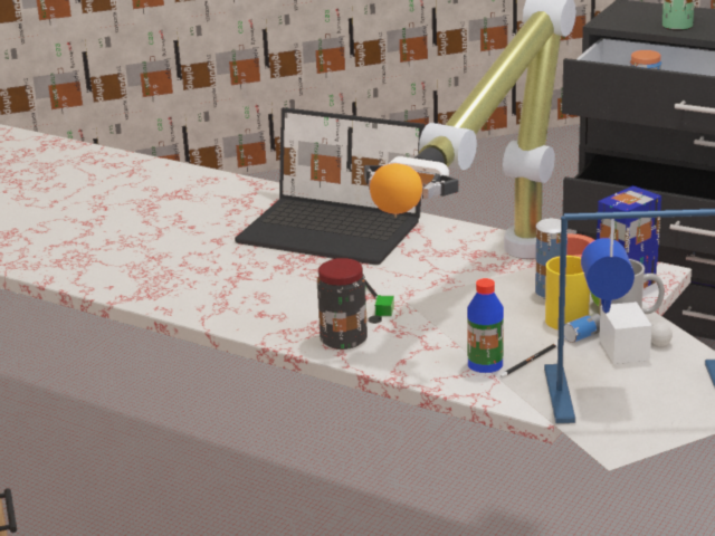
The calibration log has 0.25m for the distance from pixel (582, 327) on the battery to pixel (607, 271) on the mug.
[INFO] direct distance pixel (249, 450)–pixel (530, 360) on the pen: 1.25m
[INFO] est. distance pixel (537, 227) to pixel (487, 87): 0.25m
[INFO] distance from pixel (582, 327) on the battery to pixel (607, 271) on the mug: 0.25m
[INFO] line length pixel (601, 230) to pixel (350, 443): 1.14m
